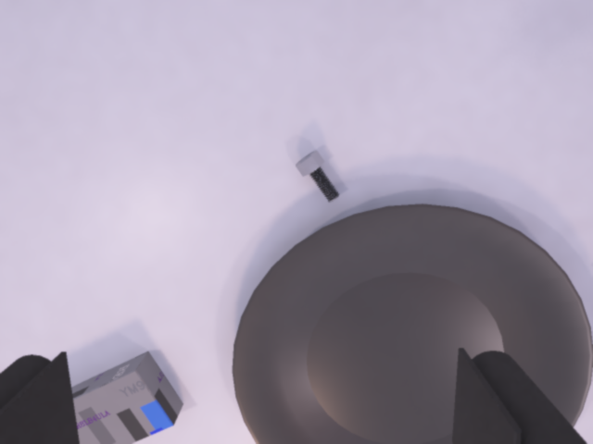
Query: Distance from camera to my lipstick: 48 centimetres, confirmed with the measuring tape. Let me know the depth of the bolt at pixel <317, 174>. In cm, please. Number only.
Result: 29.6
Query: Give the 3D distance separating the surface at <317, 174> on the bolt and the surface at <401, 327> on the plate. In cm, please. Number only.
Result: 13.2
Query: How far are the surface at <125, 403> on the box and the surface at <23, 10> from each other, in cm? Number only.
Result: 28.2
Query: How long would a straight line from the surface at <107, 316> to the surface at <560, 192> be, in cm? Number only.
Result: 34.2
